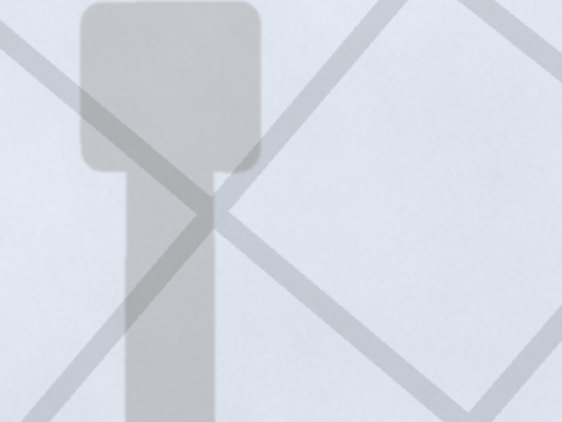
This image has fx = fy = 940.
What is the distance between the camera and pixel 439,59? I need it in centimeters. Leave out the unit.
16

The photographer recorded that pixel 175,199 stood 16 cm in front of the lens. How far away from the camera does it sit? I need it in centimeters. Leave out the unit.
16

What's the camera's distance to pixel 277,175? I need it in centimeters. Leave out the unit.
16

